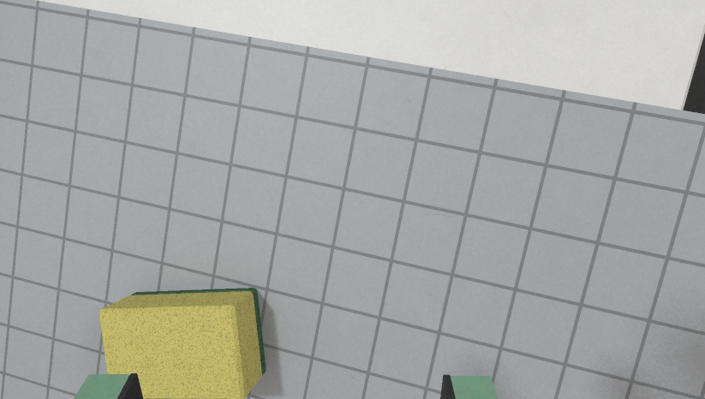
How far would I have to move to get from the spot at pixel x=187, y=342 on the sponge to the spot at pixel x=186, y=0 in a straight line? 20 cm
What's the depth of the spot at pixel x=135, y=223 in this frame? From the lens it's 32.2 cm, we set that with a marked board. 32.2 cm
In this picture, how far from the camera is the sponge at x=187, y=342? 28.4 cm
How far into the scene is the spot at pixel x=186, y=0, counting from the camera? 29.9 cm
